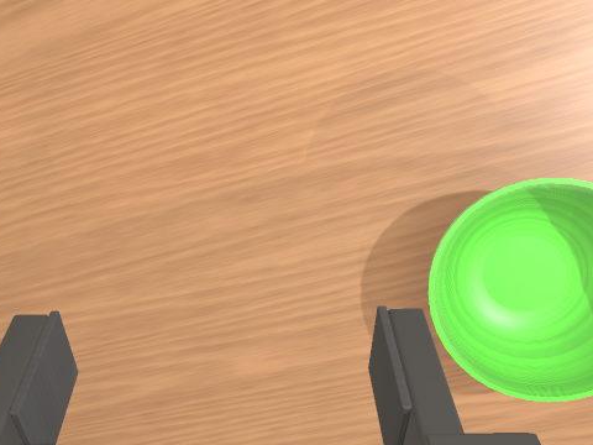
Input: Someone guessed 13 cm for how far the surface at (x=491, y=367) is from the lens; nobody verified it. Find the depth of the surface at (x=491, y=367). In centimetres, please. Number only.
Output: 35.9
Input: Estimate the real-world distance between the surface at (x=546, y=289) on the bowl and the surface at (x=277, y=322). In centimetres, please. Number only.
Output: 18.2
